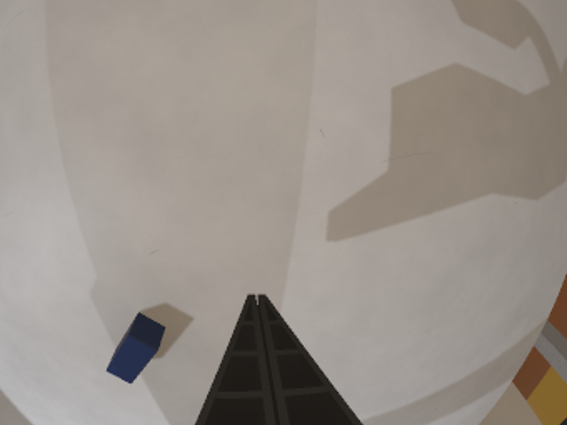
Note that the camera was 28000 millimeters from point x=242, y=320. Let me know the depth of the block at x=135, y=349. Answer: ~146 millimeters
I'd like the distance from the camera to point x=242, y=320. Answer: Roughly 95 millimeters. The 28000 millimeters figure must have the wrong number or unit.
